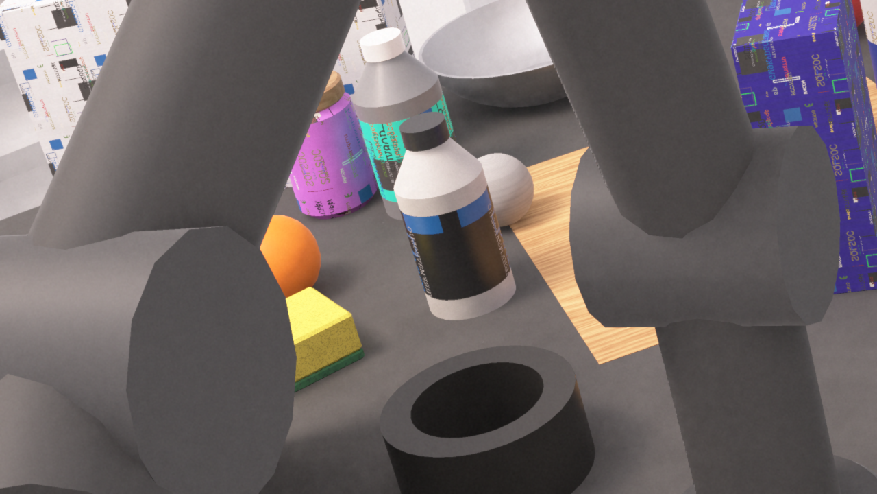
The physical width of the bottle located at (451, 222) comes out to 2.3 inches.
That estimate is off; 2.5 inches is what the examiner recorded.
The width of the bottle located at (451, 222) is 2.5 inches.
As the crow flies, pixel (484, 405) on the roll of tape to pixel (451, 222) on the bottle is 6.9 inches.
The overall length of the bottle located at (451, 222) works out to 5.9 inches.
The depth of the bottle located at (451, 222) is 55.7 inches.
